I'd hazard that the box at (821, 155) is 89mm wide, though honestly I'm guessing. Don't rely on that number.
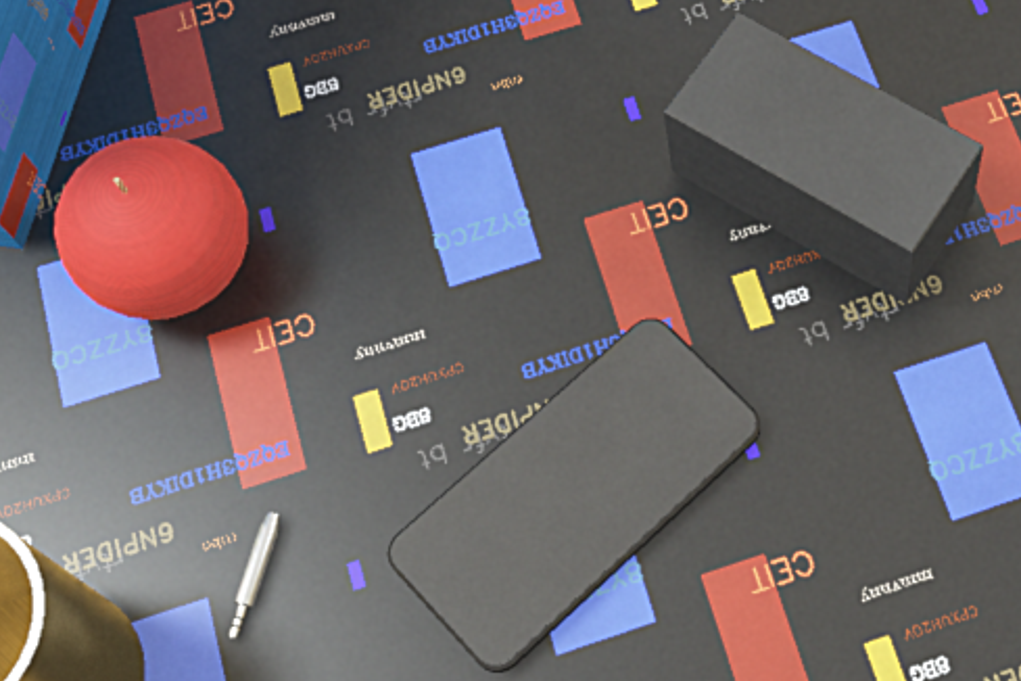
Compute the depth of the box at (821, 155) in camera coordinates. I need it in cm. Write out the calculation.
True span ≈ 7.8 cm
Edge pixels: (776, 230), (862, 80)
Apparent span = √((862 - 776)² + (230 - 80)²) = 173 px
Focal length ≈ 1870 px
Distance = focal length · true span / apparent span = 1870 · 7.8 / 173 = 84.3 cm
